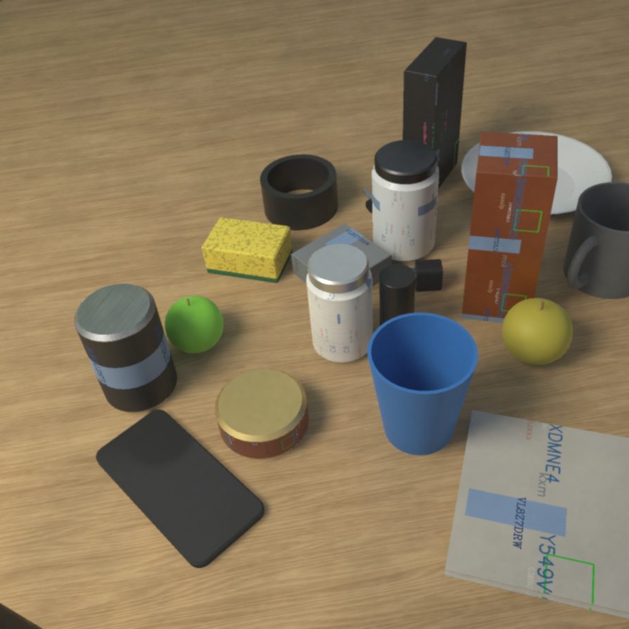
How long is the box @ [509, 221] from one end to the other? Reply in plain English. It comes to about 194 mm.
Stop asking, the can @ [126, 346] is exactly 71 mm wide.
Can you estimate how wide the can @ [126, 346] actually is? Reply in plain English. The answer is 71 mm.
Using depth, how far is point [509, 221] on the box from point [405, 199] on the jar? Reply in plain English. 136 mm
